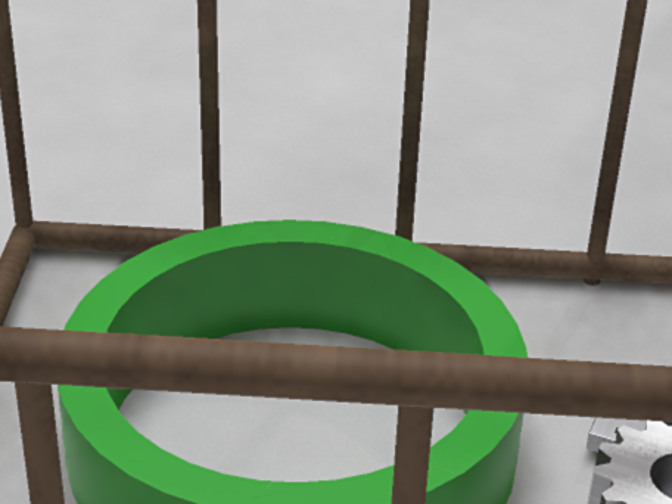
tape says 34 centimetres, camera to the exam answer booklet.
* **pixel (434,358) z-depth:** 16.8 centimetres
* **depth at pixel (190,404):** 30.9 centimetres
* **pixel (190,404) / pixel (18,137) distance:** 7.8 centimetres
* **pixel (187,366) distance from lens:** 16.7 centimetres
